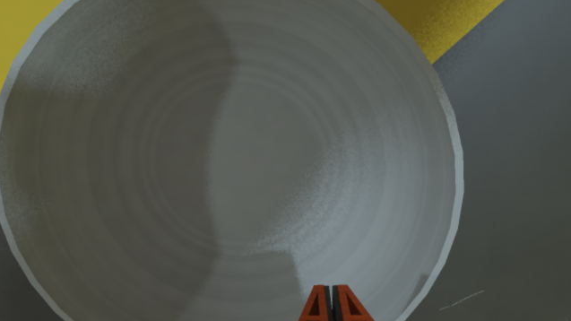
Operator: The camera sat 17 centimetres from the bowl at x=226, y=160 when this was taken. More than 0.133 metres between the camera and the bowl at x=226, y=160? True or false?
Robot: True.
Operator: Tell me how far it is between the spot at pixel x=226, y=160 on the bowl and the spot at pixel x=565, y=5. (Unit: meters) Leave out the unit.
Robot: 0.133
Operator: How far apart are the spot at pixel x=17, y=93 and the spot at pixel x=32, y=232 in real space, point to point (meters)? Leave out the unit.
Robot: 0.047
